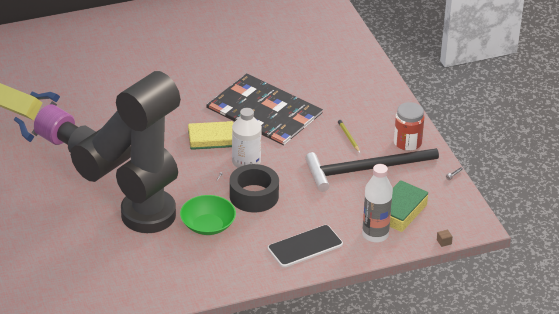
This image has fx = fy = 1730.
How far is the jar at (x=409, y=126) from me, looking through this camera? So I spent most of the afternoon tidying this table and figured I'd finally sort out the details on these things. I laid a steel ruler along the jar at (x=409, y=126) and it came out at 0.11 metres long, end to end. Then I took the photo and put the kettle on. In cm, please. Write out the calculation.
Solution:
Physical size = 11.0 cm (as stated)
Endpoints: (407, 150), (411, 102)
Size in the image = sqrt((411 - 407)^2 + (150 - 102)^2) = 48 px
Depth = focal length * physical size / size in the image = 1730 * 11.0 / 48 = 396.5 cm
